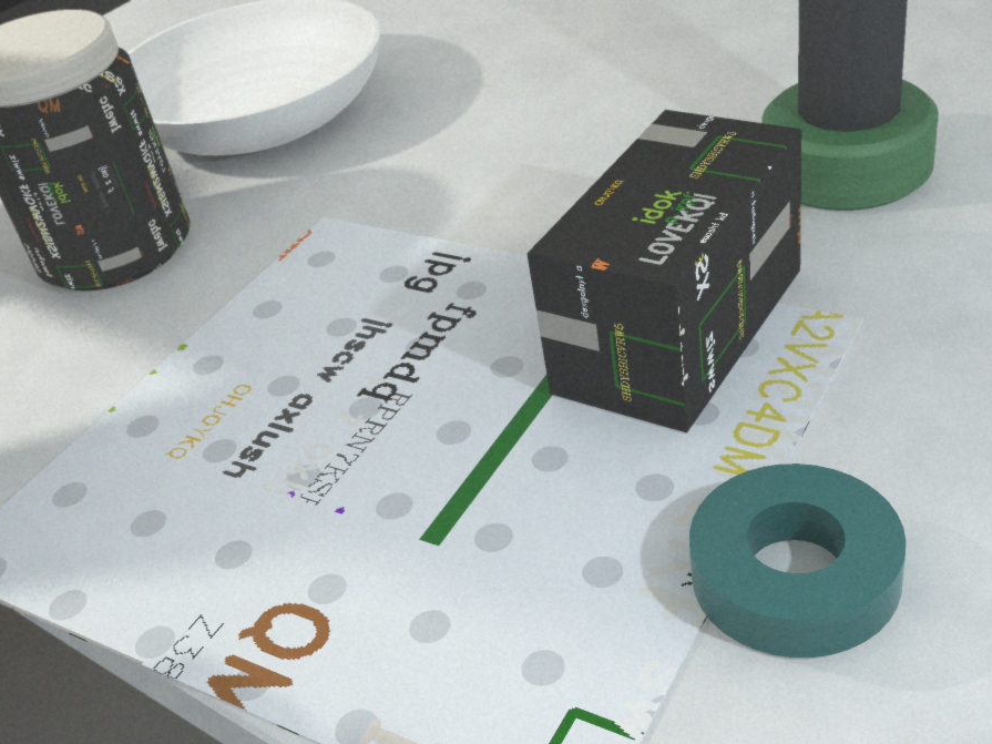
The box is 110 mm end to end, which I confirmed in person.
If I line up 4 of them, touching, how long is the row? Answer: Going by the figure you gave, it's 440 mm.
